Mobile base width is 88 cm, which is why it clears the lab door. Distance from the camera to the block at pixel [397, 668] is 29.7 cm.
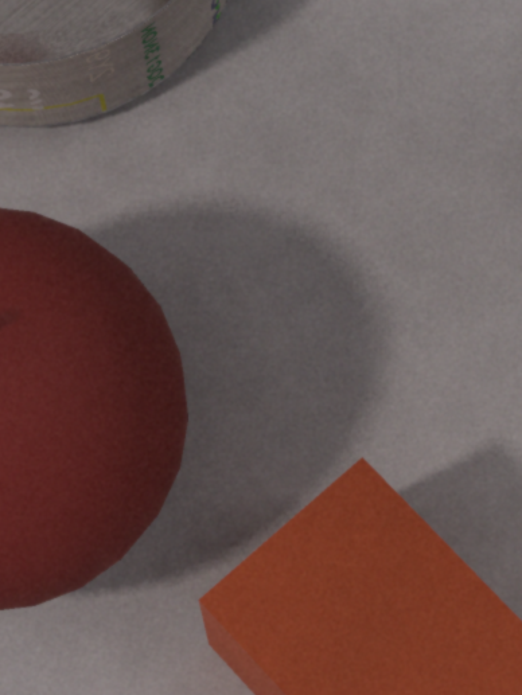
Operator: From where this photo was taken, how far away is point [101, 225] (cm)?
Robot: It's 34.7 cm away.
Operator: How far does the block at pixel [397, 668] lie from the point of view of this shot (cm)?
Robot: 29.7 cm, going by the figure you gave.
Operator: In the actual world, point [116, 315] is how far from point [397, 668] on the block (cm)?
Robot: Straight line: 5.8 cm.
